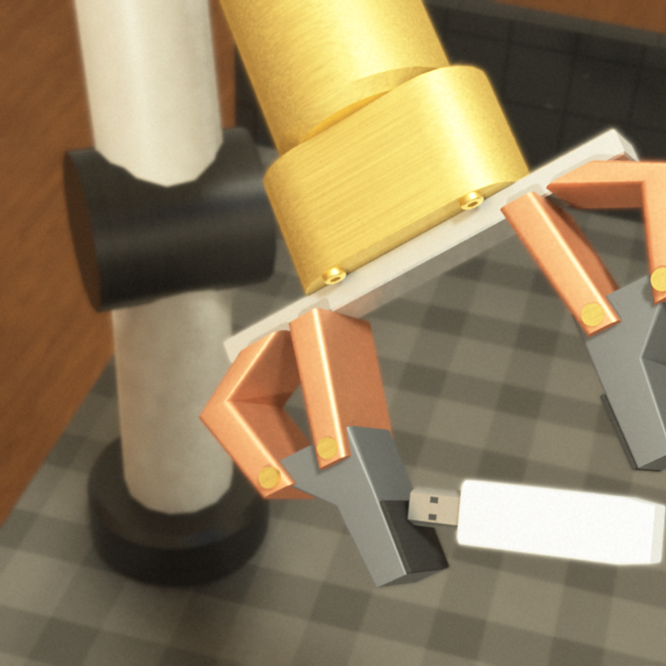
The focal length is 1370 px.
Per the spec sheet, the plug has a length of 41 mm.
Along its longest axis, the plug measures 41 mm.
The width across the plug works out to 10 mm.
